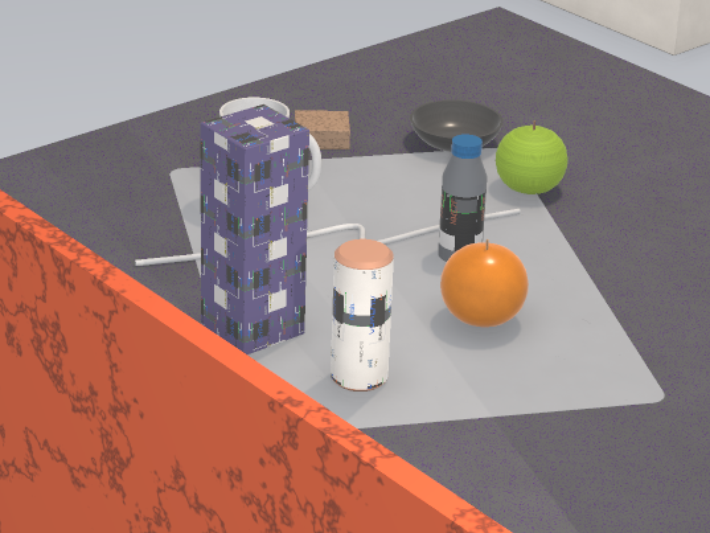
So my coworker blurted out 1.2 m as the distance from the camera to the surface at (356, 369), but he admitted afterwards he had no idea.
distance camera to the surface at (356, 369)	1.86 m
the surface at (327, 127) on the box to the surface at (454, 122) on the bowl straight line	0.16 m
